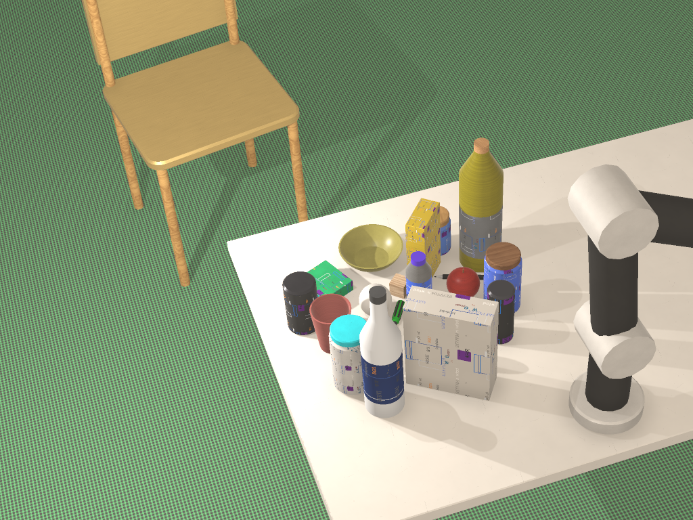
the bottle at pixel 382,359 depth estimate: 2.3 meters.
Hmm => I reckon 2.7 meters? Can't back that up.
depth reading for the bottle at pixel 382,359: 2.3 meters.
